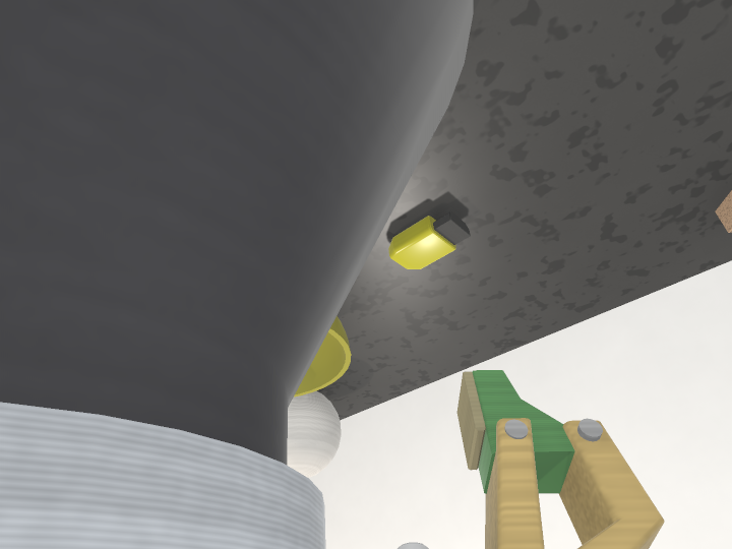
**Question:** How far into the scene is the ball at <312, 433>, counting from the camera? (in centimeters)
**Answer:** I'd estimate 36.5 cm.

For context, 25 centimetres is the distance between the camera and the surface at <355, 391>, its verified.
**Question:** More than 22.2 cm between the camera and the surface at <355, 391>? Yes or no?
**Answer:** yes

